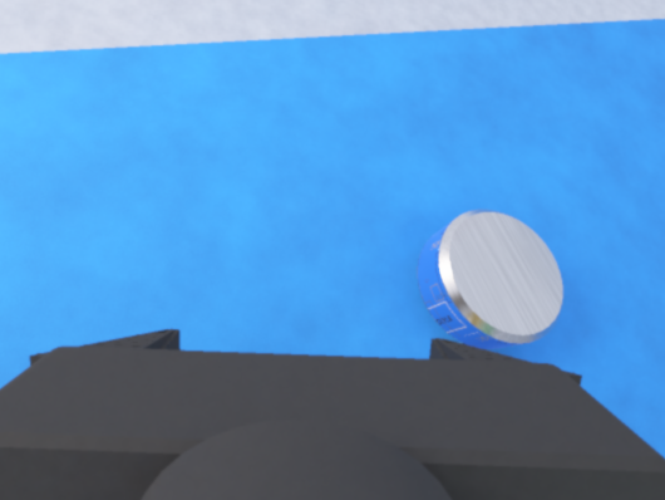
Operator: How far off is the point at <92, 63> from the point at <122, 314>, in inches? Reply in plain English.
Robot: The straight-line distance between the point at <122, 314> and the point at <92, 63> is 6.8 in.
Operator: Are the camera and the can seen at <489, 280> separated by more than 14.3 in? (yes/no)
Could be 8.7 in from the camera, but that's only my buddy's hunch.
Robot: No
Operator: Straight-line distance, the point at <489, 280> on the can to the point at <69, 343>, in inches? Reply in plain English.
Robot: A straight line from the point at <489, 280> on the can to the point at <69, 343> would be 9.1 in long.
